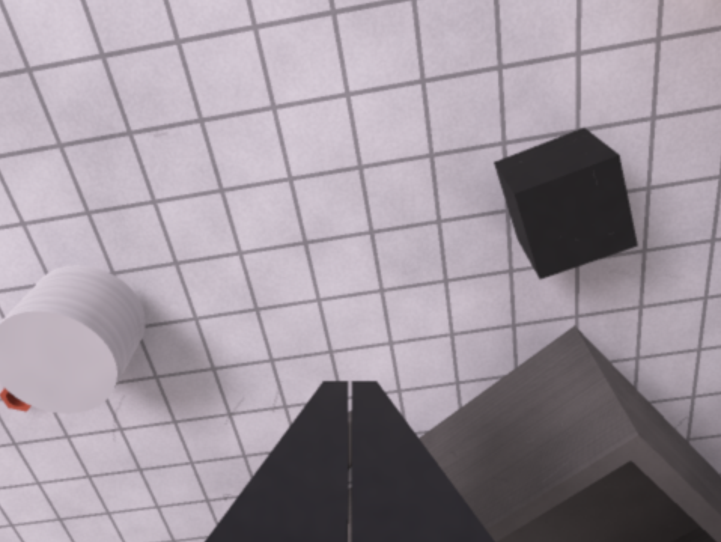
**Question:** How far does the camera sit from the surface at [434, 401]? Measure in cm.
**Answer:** 19.8 cm

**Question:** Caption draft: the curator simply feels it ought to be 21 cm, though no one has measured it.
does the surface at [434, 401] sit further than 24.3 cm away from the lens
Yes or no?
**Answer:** no

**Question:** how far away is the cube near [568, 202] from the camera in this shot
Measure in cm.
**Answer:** 14.1 cm

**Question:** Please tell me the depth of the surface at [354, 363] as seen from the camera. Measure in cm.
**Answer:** 19.1 cm

